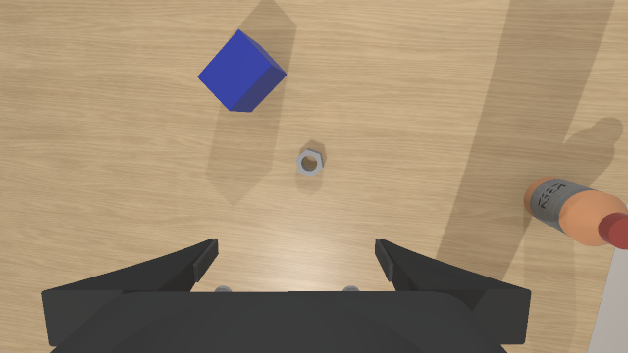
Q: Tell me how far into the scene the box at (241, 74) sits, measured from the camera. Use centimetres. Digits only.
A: 33.9
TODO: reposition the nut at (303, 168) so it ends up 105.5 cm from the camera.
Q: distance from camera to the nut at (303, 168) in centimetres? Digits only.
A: 41
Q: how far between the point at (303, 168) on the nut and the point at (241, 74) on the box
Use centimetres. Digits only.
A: 13.8
